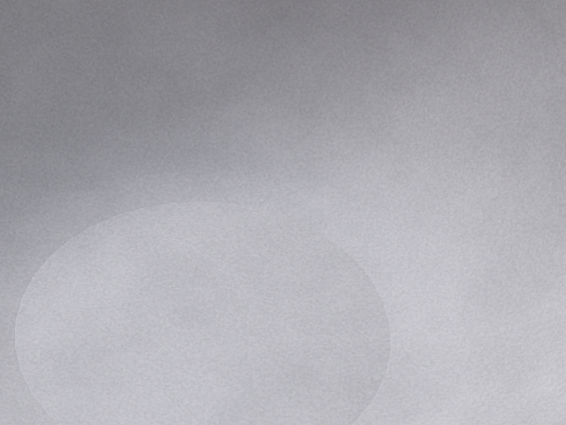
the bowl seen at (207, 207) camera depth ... 31 centimeters.
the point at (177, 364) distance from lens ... 27 centimeters.
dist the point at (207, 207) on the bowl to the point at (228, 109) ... 3 centimeters.
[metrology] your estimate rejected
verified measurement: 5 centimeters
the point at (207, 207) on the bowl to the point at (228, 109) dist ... 5 centimeters.
